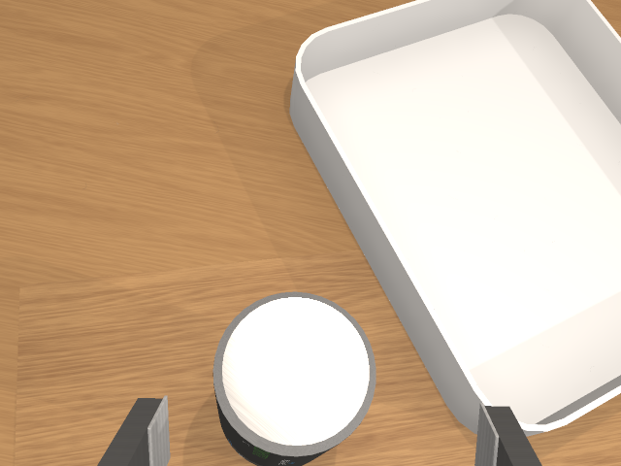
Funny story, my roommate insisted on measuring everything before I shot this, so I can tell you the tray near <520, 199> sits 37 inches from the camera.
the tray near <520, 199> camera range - 37 inches
